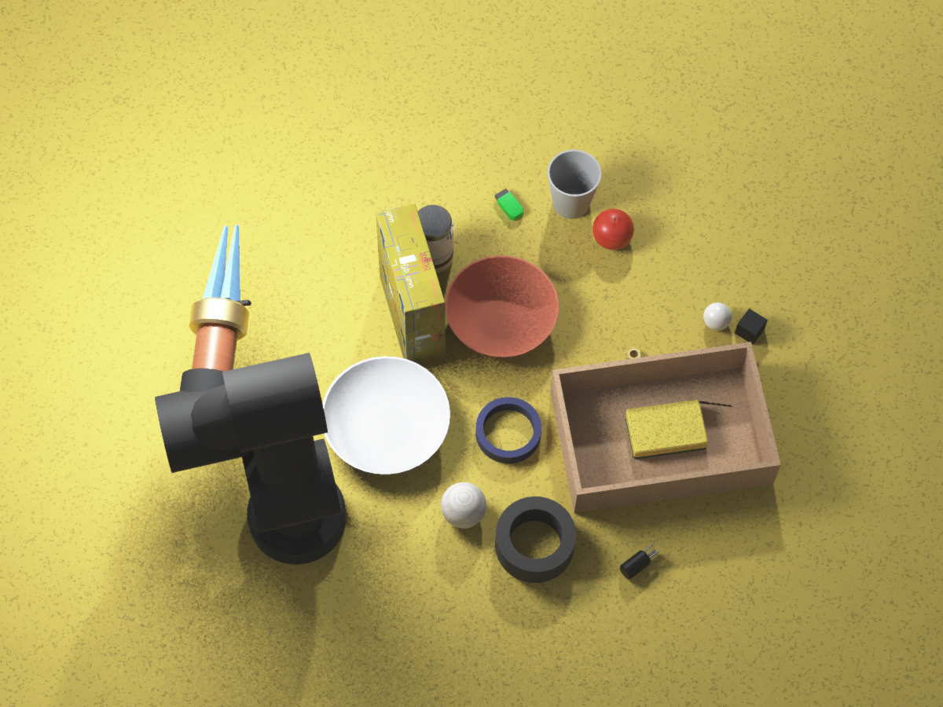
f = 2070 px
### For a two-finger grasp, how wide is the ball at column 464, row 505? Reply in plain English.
0.06 m or so.

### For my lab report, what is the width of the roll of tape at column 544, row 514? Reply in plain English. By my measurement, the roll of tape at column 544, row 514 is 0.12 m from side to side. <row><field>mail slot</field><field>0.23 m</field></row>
0.12 m

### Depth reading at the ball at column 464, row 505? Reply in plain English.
That's 3.11 m.

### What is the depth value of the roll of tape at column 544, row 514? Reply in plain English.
Depth: 3.14 m.

